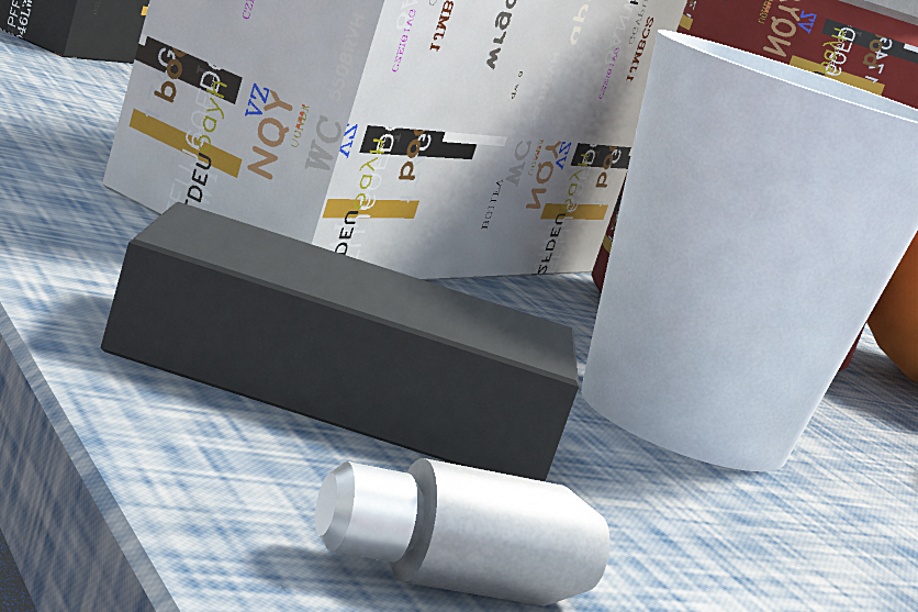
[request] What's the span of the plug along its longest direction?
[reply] The longest visible dimension of the plug is 4.6 centimetres.
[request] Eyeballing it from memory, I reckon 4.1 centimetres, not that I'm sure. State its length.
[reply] The true length of the plug, not its pixel size, is 4.6 centimetres.
